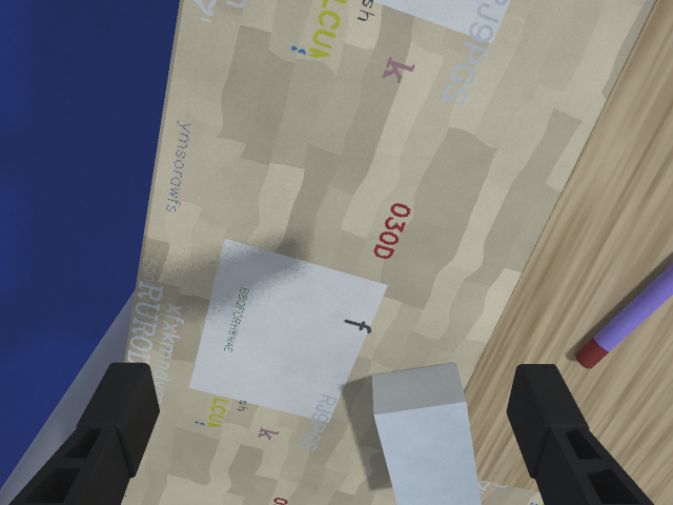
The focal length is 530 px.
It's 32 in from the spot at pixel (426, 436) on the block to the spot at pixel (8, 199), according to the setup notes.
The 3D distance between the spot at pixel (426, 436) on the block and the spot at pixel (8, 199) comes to 32 in.
